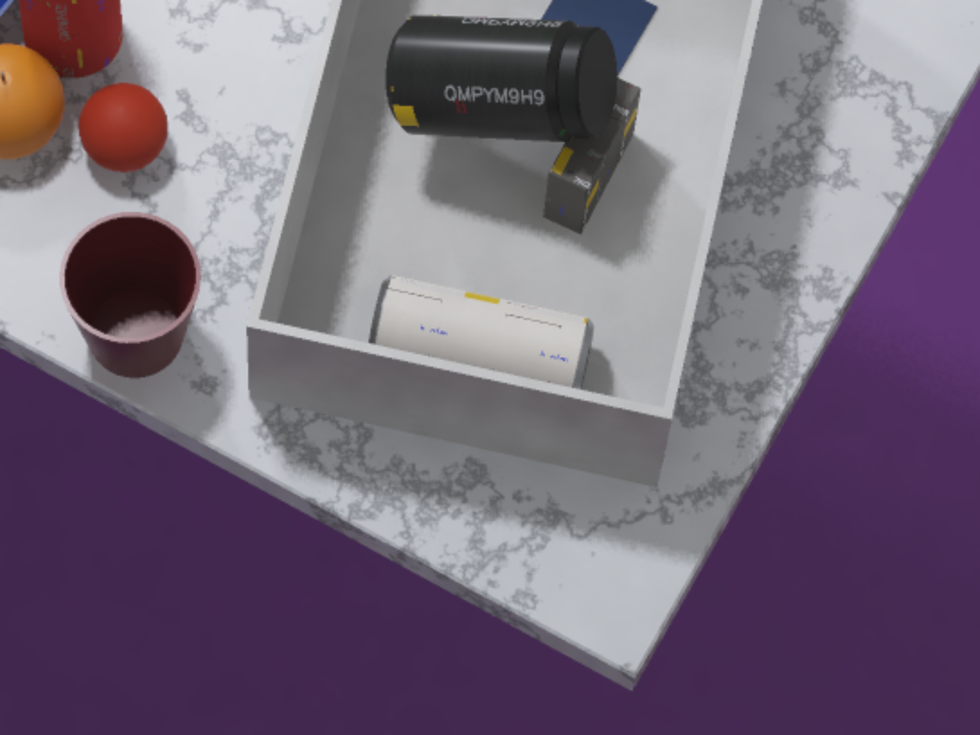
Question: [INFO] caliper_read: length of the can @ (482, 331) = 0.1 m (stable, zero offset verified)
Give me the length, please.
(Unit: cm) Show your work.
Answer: Actual size ≈ 10.0 cm (given)
There's nothing to calculate: the length is 10.0 cm.
